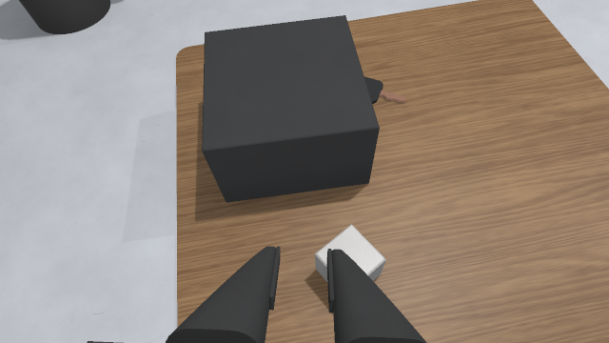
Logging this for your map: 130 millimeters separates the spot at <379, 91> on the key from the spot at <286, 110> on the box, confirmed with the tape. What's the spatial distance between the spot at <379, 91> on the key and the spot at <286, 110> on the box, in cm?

I get 13 centimeters.

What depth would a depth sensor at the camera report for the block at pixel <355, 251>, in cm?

The camera is 24.1 centimeters from the block at pixel <355, 251>.

